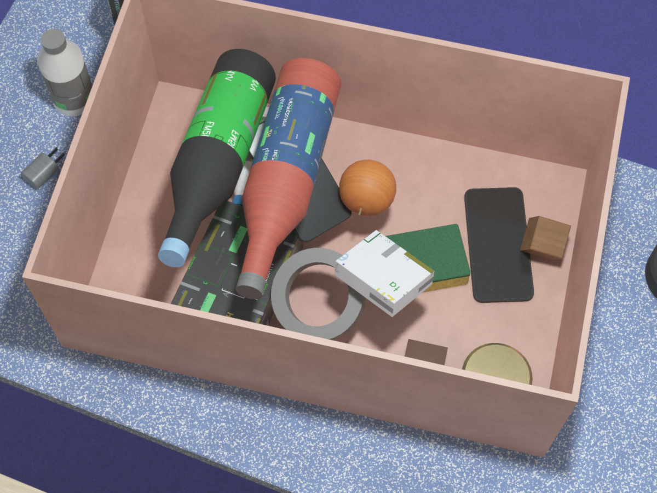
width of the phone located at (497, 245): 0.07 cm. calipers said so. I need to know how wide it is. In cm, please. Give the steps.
0.07 cm can't be right, so I'll go by the picture.
Distance from the camera ≈ 156.5 cm
Edges: (469, 247), (522, 243)
Span in the image = √((522 − 469)² + (247 − 243)²) = 53 px
Focal length ≈ 1230 px
Actual span = distance from the camera × span in the image / focal length = 156.5 × 53 / 1230 = 6.7 cm
